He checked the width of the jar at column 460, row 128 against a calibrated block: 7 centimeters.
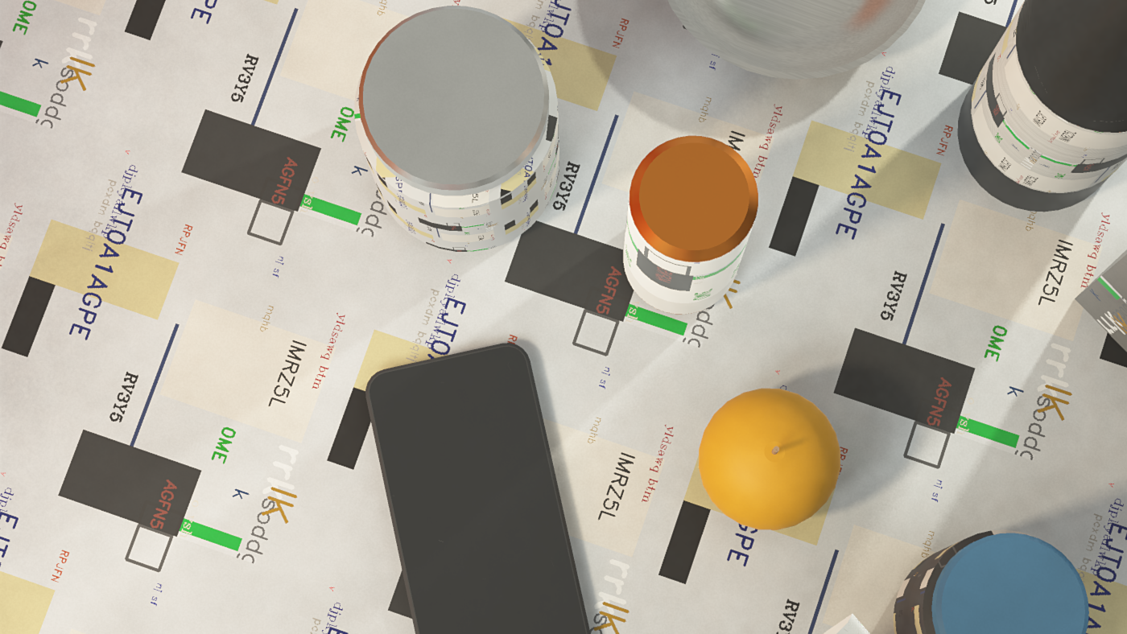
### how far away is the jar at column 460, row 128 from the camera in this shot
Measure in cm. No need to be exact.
81 centimeters.

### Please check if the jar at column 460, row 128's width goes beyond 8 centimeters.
Nope.

